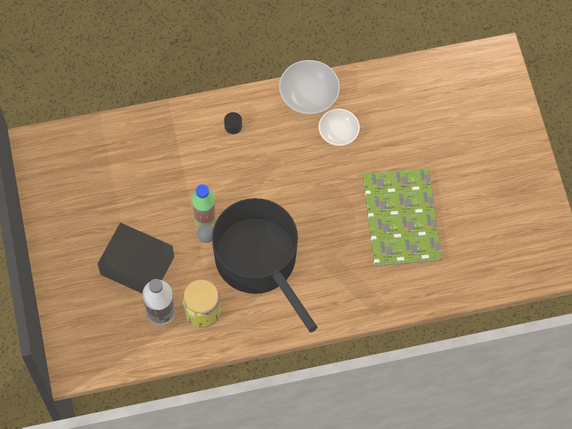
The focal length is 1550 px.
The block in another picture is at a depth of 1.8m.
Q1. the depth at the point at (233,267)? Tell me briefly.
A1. About 3.68m.

